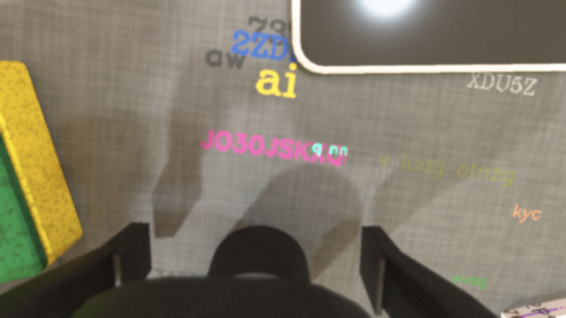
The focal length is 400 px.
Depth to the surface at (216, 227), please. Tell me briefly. Approximately 160 millimetres.
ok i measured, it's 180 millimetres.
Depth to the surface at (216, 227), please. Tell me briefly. From what you told me, 180 millimetres.
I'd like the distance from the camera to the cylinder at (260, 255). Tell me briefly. Depth: 151 millimetres.
